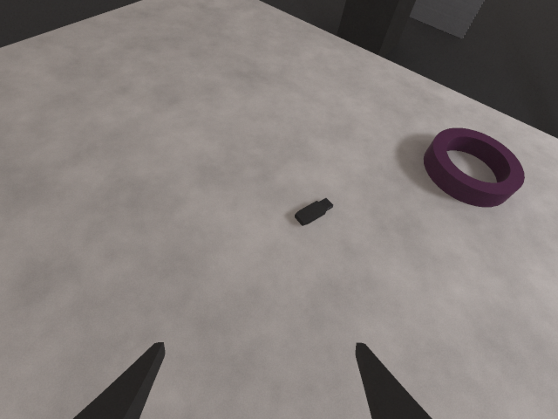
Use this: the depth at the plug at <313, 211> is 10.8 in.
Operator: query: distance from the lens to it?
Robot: 10.8 in
